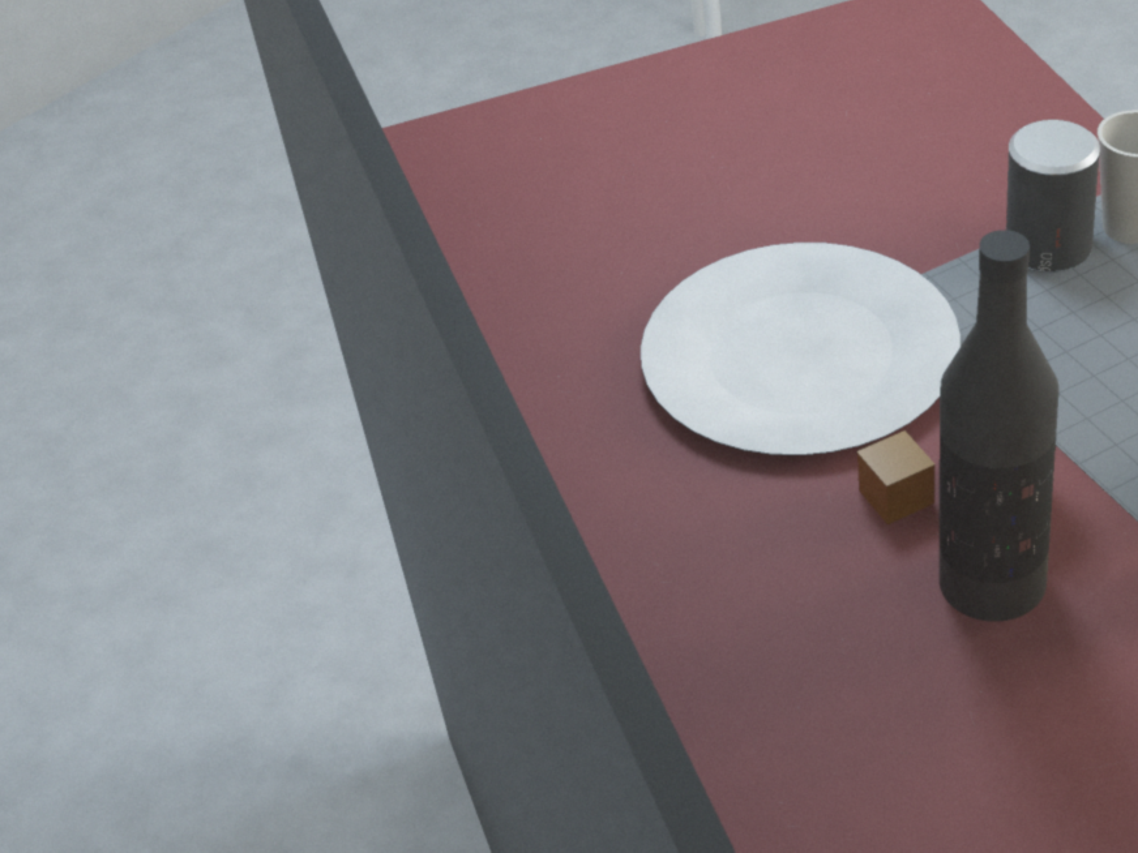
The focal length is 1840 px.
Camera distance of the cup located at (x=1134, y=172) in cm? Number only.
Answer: 152.1
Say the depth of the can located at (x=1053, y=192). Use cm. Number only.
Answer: 149.5
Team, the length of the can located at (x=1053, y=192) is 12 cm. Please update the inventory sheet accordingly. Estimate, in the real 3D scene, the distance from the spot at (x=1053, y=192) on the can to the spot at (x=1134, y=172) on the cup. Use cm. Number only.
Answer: 7.4
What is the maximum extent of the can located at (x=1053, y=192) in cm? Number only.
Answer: 12
